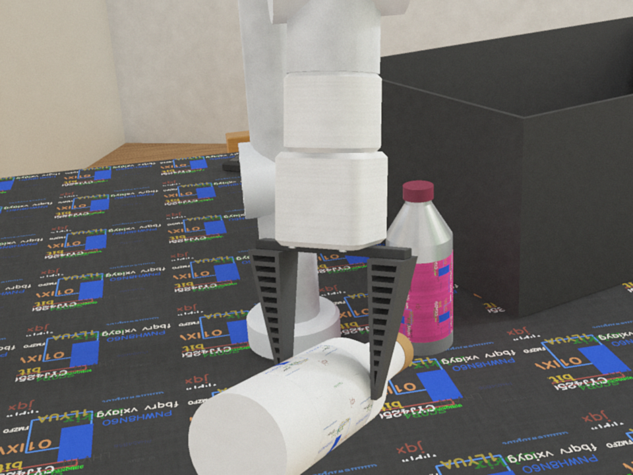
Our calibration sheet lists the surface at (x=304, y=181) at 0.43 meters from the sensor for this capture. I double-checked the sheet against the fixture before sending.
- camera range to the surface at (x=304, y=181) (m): 0.43
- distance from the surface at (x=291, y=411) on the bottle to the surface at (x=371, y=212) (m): 0.11
